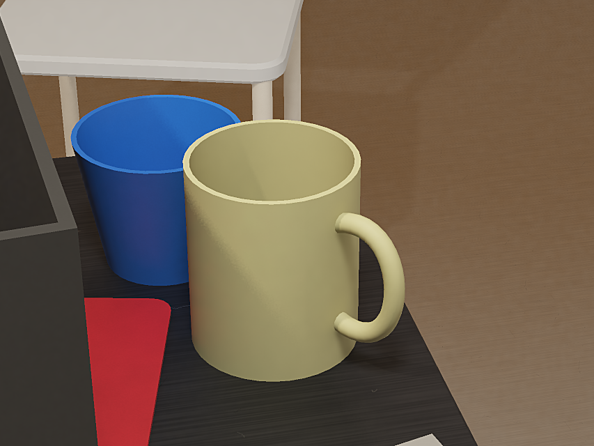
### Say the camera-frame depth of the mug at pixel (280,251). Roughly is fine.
roughly 27 inches

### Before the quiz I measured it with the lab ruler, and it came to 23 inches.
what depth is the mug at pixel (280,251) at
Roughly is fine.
23 inches

